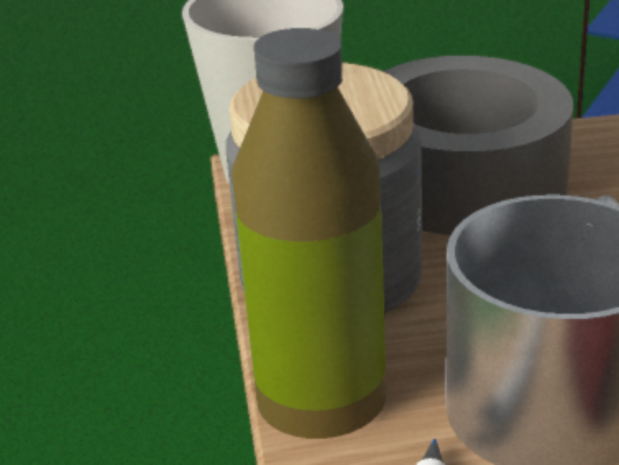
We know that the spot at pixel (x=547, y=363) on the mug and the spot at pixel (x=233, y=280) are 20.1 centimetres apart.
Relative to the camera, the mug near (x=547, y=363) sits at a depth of 43.4 centimetres.
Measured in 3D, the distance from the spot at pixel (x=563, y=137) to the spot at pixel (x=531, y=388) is 20.7 centimetres.
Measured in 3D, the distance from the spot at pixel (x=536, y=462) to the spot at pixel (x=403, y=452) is 5.4 centimetres.
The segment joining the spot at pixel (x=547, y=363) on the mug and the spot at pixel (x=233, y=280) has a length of 20.1 centimetres.
